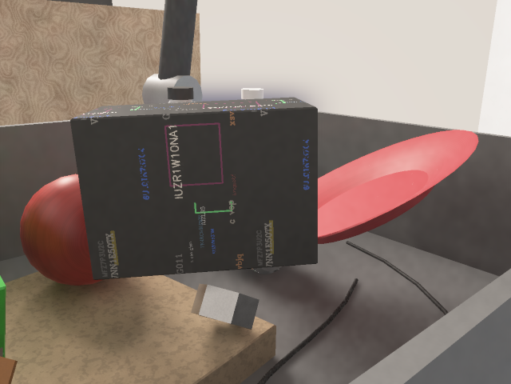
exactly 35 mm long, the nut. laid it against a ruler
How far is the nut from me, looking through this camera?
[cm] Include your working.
True size = 3.5 cm (your figure)
Endpoints: (194, 297), (255, 314)
Size in pixels = sqrt((255 - 194)^2 + (314 - 297)^2) = 63 px
Focal length: about 470 px
Distance from the camera = focal length * true size / size in pixels = 470 * 3.5 / 63 = 26.1 cm
